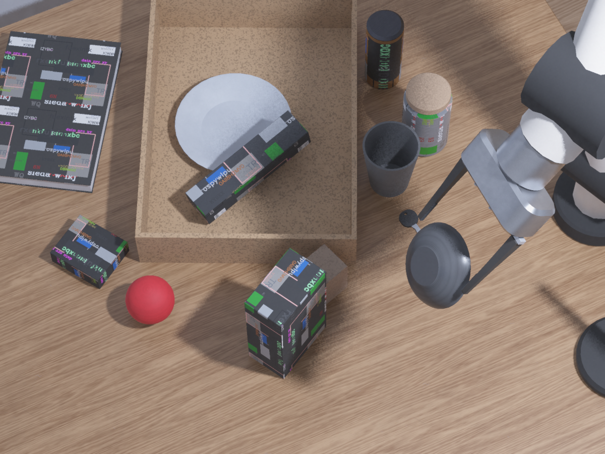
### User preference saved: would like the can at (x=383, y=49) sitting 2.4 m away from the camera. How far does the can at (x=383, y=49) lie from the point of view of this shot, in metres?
2.49 m

